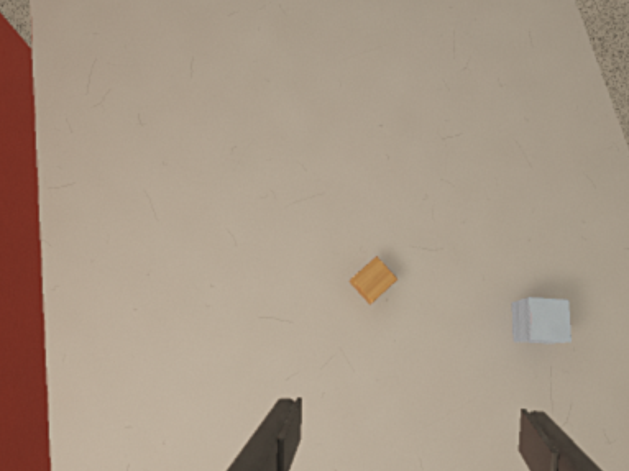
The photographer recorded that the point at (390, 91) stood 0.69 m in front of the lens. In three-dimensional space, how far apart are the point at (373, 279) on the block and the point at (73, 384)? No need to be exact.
~0.38 m.
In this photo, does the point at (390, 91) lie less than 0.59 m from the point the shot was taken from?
No.
